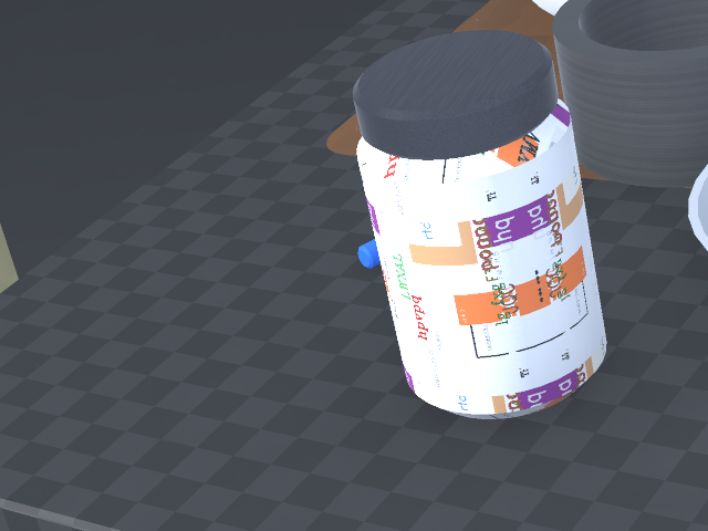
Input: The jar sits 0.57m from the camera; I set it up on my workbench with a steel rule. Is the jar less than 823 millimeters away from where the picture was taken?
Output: yes
